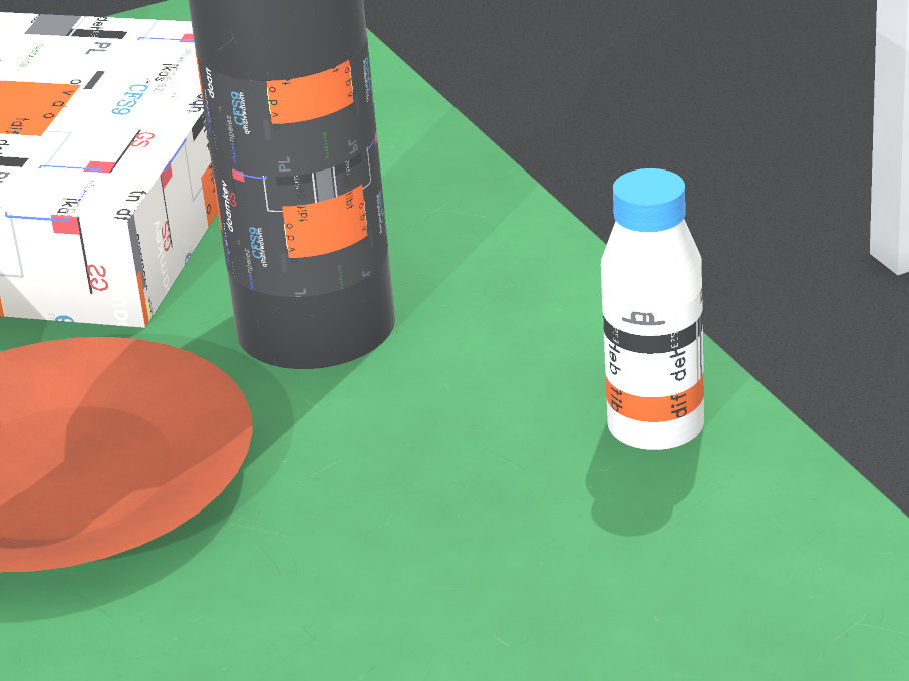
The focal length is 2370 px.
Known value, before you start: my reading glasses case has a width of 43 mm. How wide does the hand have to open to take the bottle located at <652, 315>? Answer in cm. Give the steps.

Depth ≈ 100.3 cm
Opposite edges: (602, 310), (701, 308)
Size in the image = √((701 − 602)² + (310 − 308)²) = 99 px
Physical size = depth × size in the image ÷ focal length = 100.3 × 99 ÷ 2370 = 4.2 cm
